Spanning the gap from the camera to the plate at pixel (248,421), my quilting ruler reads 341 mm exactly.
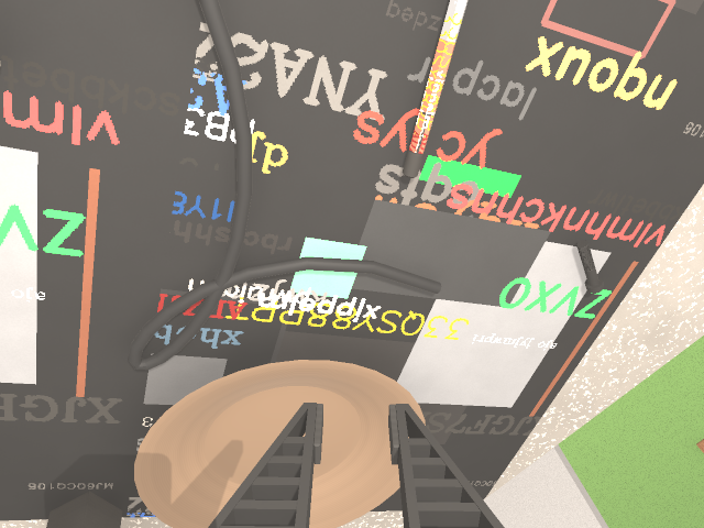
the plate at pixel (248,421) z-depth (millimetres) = 341
